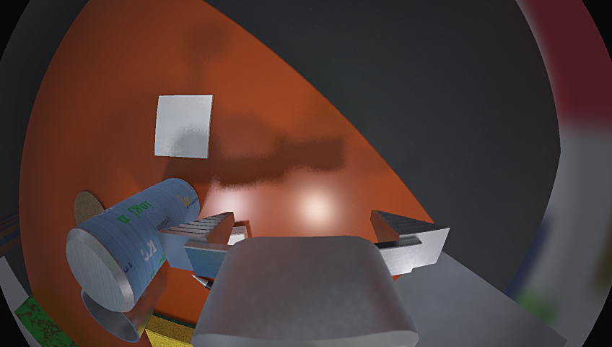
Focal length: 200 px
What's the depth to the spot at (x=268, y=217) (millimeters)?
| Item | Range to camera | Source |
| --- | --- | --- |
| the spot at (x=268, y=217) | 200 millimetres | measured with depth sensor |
200 millimetres.
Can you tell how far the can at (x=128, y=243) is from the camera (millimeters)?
About 70 millimetres.
